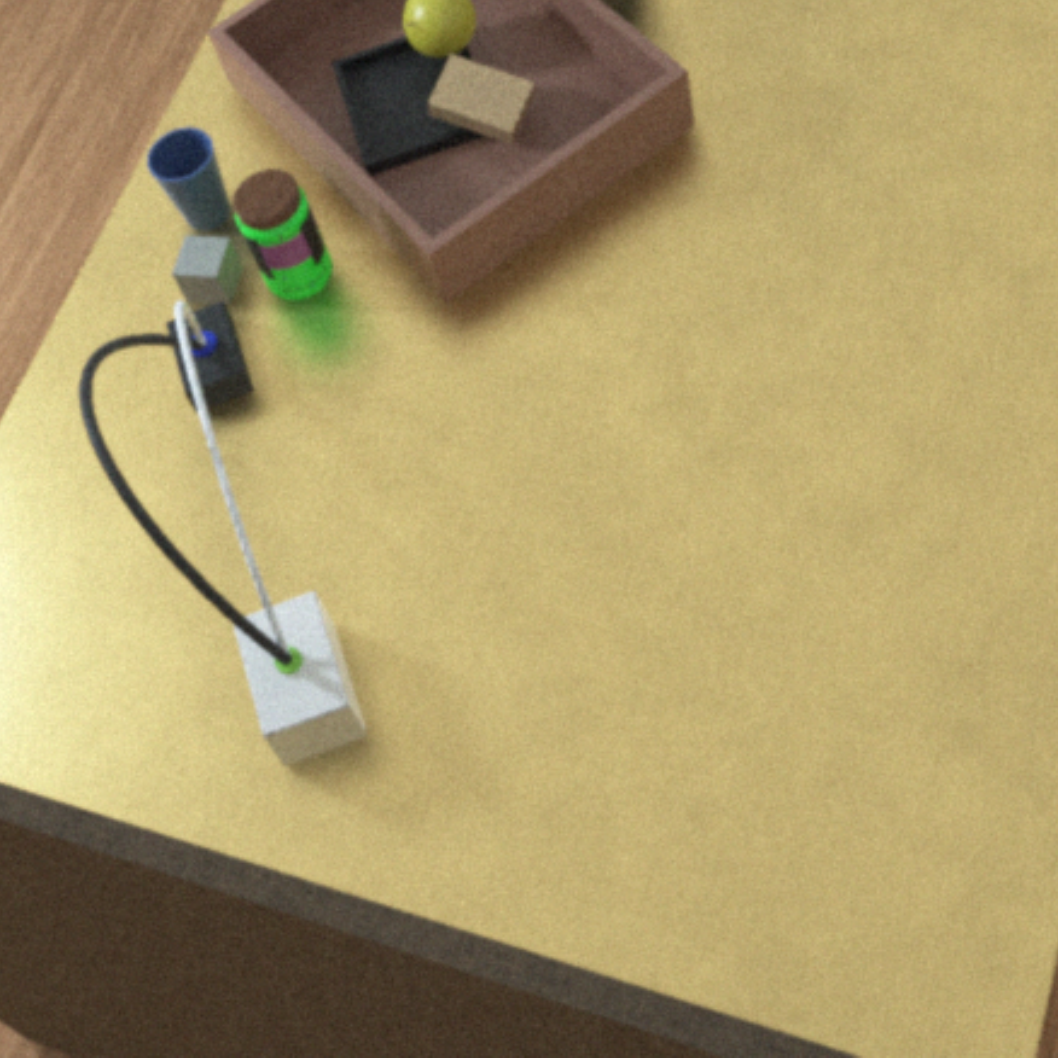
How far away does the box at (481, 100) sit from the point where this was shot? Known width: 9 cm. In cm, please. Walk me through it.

True size ≈ 9.0 cm (your figure)
Opposite edges: (437, 83), (524, 113)
Size in the image = √((524 - 437)² + (113 - 83)²) = 92 px
Focal length ≈ 1870 px
Distance from the camera = focal length · true size / size in the image = 1870 · 9.0 / 92 = 182.9 cm
